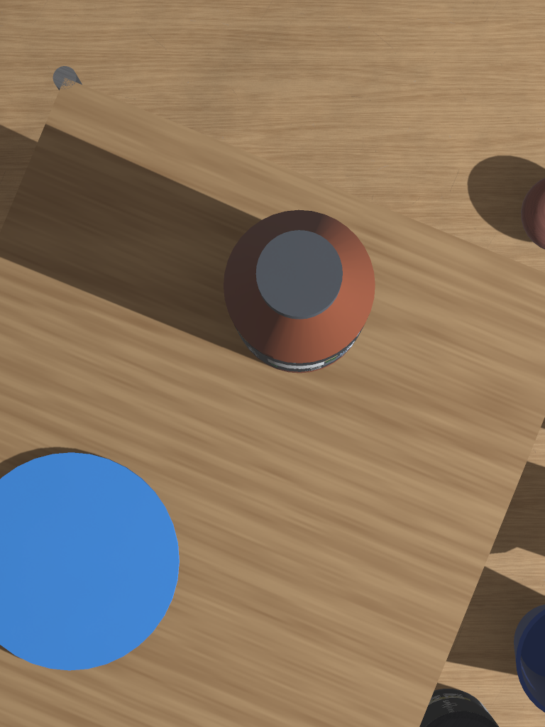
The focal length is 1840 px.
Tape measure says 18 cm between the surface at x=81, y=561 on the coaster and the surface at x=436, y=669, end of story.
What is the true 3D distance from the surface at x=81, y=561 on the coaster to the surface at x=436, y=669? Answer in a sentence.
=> It comes to 18 cm.
